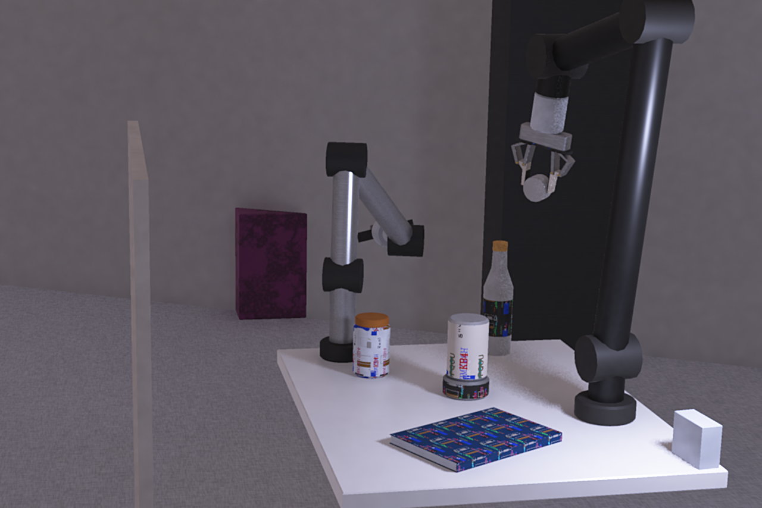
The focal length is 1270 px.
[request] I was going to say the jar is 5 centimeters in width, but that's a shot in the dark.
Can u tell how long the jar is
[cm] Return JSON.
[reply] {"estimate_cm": 13}
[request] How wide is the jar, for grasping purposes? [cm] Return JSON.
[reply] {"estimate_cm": 7}
